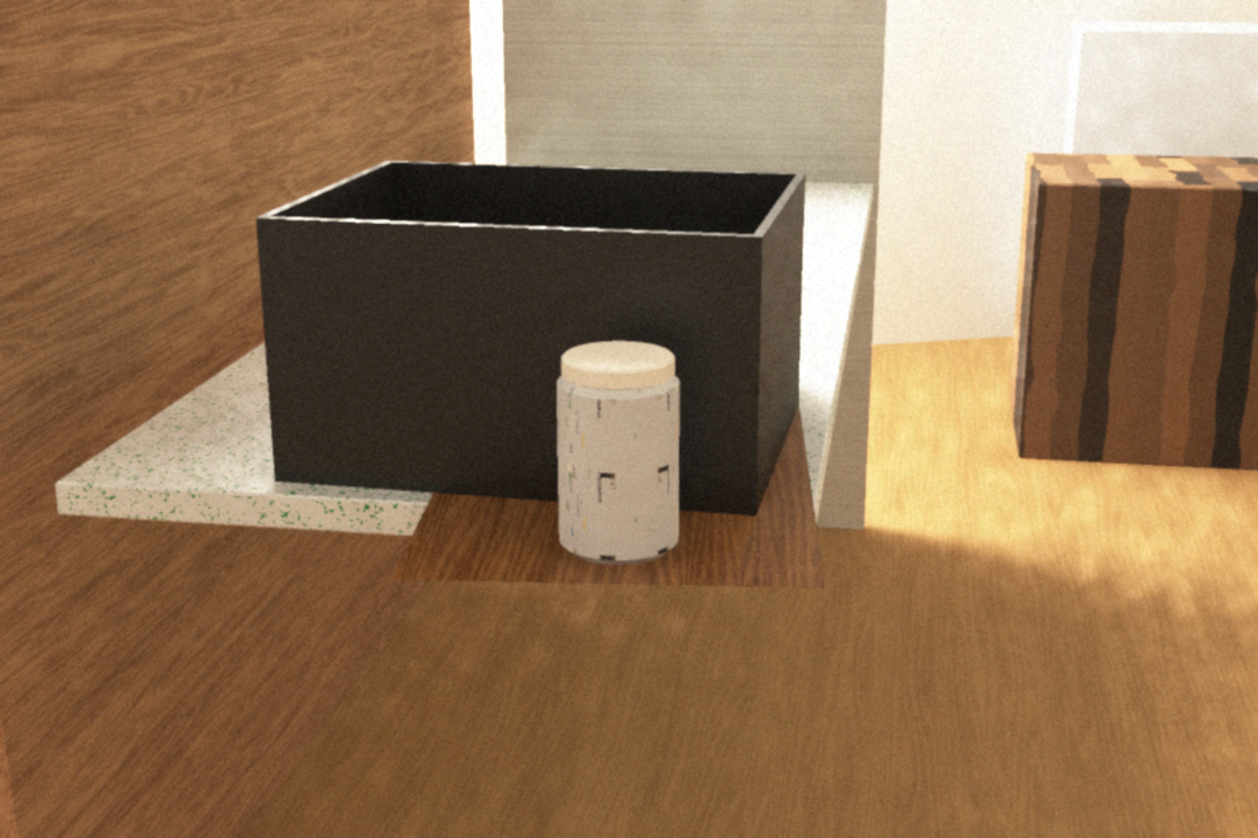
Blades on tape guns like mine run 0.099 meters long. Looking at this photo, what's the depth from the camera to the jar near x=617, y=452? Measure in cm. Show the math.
Physical size: about 16.0 cm
Edges: (618, 342), (618, 563)
Apparent size = 563 - 342 = 221 px
Focal length: about 1650 px
Distance = focal length * physical size / apparent size = 1650 * 16.0 / 221 = 119.5 cm
